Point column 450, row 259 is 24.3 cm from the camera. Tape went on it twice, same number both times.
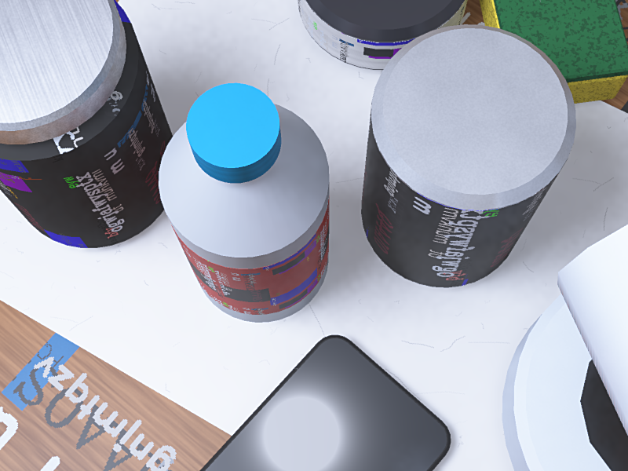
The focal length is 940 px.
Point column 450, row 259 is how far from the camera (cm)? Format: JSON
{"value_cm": 24.3}
